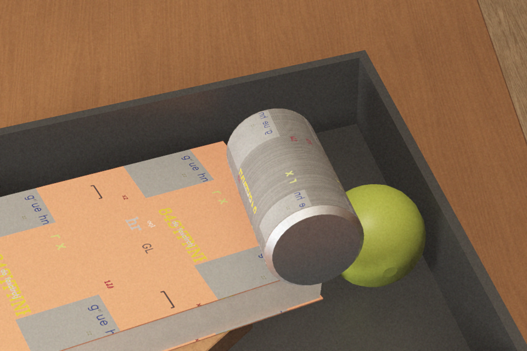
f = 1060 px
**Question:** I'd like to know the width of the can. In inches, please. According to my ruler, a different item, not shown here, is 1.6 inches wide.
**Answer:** 2.5 inches

